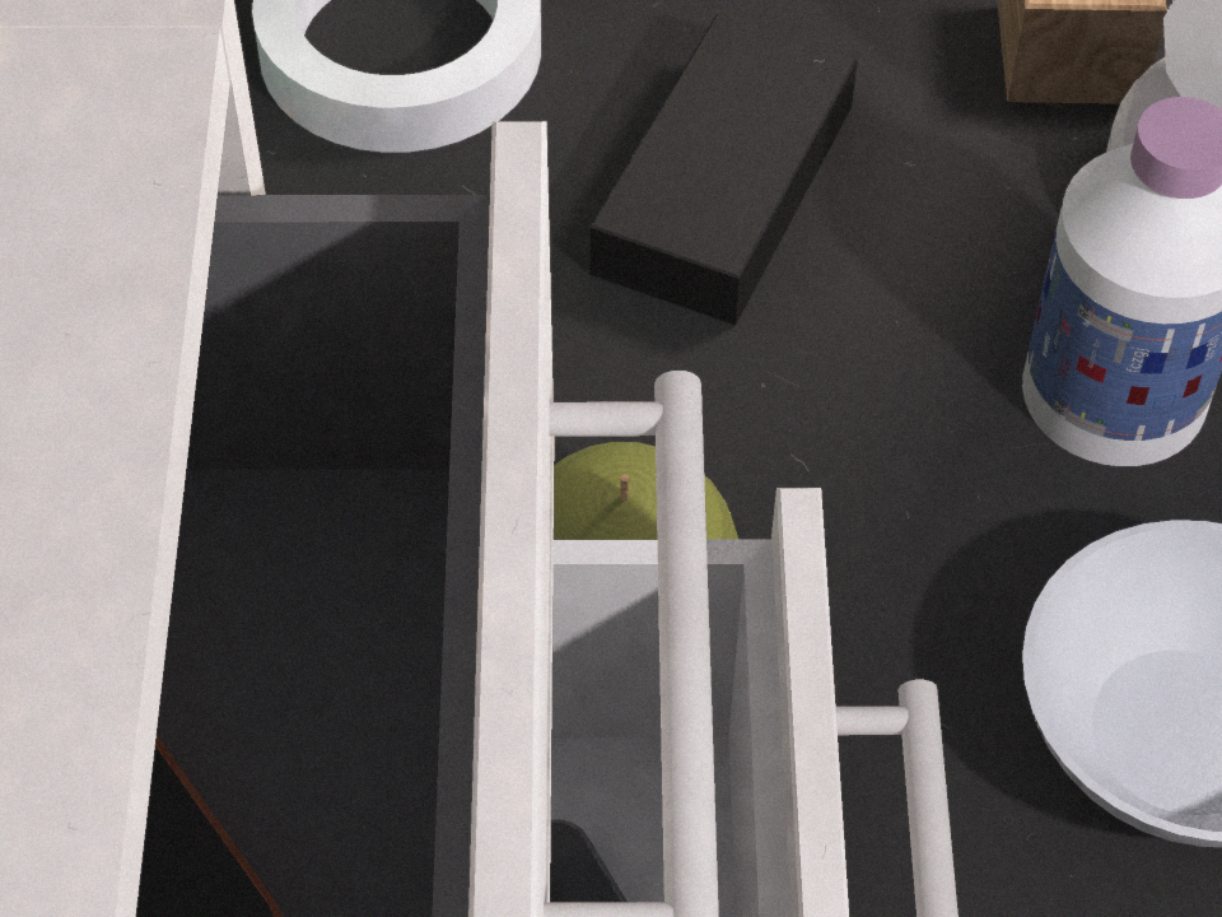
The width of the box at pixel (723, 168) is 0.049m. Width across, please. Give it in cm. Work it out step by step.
Actual size ≈ 4.9 cm (from the question)
So the width is 4.9 cm.
